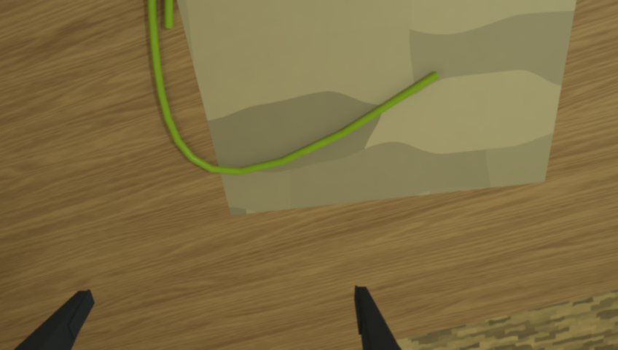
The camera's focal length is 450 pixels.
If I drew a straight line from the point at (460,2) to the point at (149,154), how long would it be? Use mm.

290 mm

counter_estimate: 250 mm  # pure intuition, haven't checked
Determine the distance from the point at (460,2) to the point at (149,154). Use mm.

290 mm

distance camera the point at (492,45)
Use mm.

358 mm

